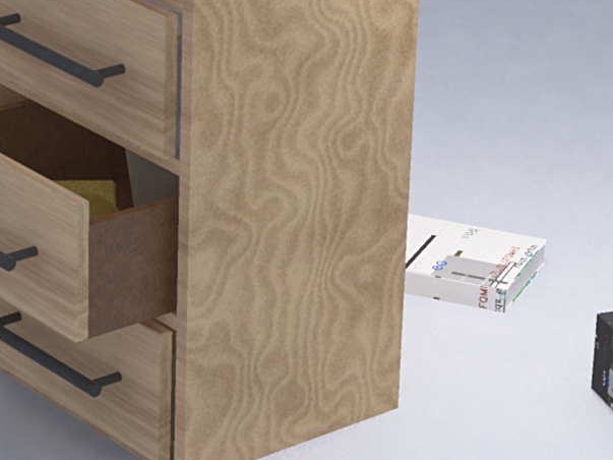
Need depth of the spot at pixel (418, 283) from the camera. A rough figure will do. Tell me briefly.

Looks like 2.8 meters.

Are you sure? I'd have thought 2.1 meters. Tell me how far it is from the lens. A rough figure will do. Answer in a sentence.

The camera is 2.8 meters from the spot at pixel (418, 283).

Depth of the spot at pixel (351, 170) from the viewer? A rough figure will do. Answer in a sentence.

It's about 2.4 meters away.

